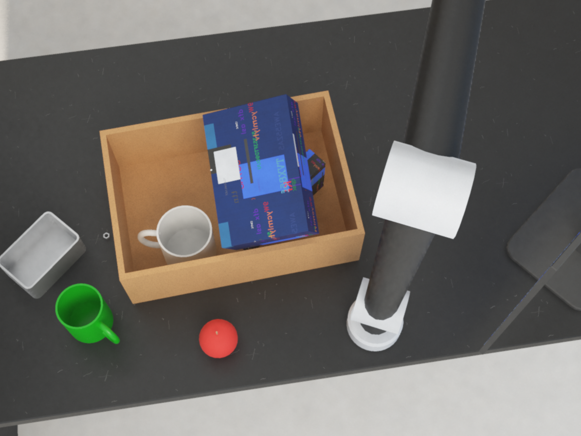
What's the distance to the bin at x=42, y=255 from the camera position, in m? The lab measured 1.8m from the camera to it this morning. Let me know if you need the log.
1.8
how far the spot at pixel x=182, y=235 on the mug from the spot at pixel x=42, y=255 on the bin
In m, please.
0.3
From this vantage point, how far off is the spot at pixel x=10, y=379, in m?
1.7
